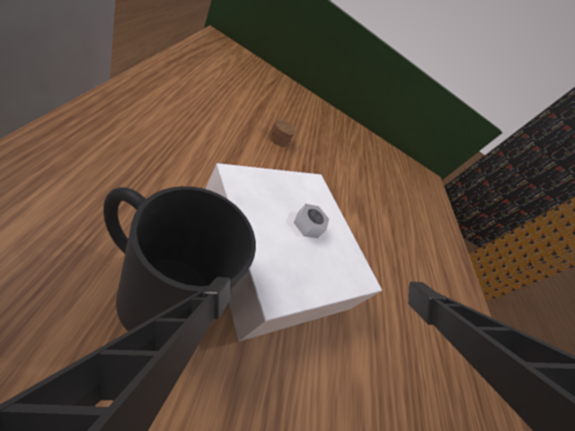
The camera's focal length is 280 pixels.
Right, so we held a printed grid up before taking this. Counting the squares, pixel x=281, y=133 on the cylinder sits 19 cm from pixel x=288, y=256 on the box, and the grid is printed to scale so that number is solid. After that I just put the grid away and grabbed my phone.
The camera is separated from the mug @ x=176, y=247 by 18 cm.
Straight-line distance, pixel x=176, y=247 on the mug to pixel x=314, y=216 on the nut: 11 cm.
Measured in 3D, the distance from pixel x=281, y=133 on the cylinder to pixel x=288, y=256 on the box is 19 cm.
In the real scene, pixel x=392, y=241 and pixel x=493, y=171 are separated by 155 cm, point to point.
